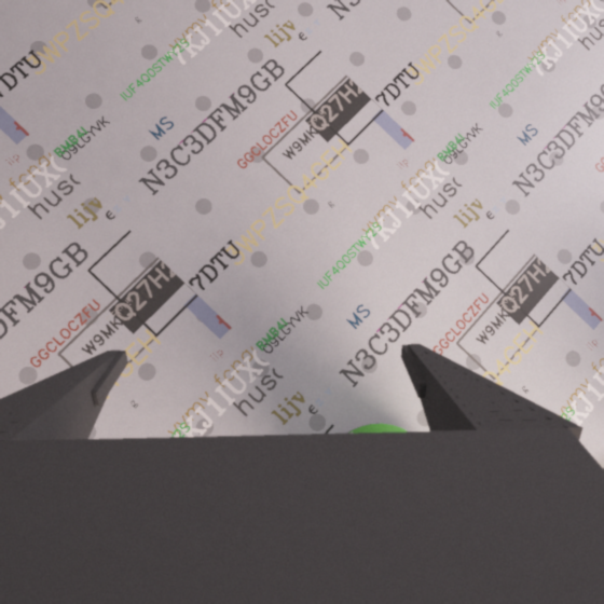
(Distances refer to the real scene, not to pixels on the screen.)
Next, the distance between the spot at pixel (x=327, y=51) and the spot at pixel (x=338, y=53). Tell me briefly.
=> Close to 0.7 cm.
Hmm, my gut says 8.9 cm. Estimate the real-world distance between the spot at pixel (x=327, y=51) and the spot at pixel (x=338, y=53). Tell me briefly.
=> Looks like 0.7 cm.
